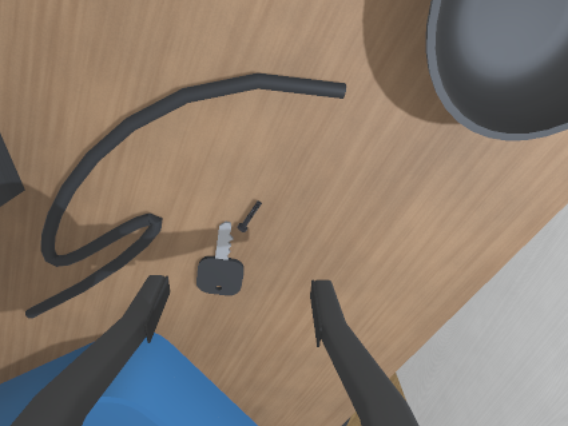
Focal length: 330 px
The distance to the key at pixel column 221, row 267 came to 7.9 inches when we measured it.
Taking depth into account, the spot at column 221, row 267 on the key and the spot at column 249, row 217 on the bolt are 1.6 inches apart.
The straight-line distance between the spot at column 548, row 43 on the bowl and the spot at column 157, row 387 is 10.8 inches.
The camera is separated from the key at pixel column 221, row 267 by 7.9 inches.
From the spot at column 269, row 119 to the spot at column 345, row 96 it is 1.5 inches.
